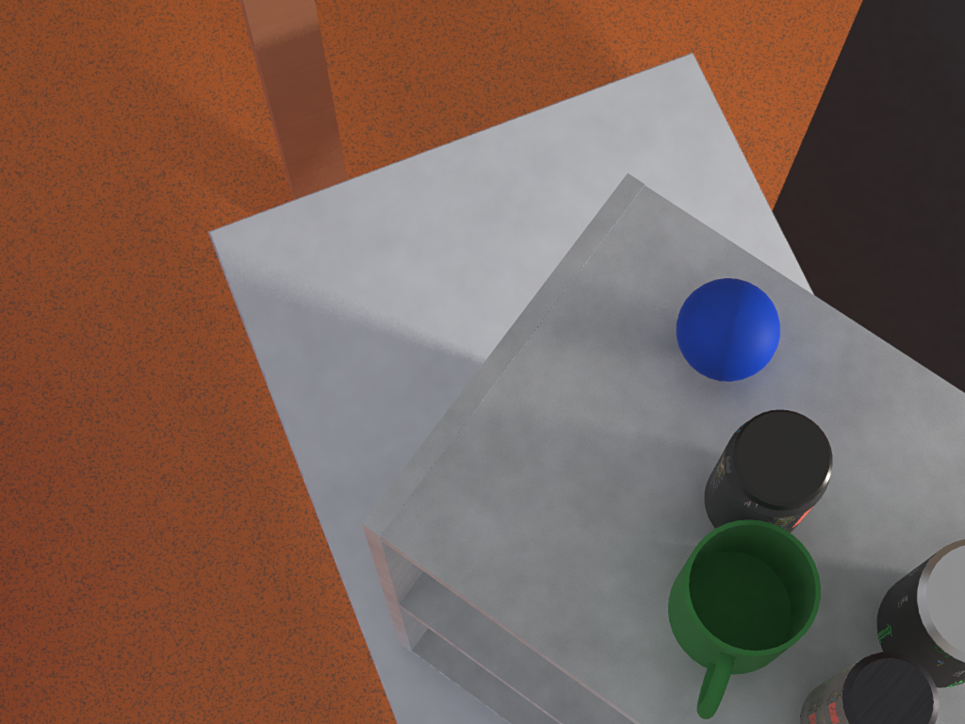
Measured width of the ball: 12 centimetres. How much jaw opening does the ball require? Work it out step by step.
Physical size = 12.0 cm, as given
There's nothing to calculate: the width is 12.0 cm.
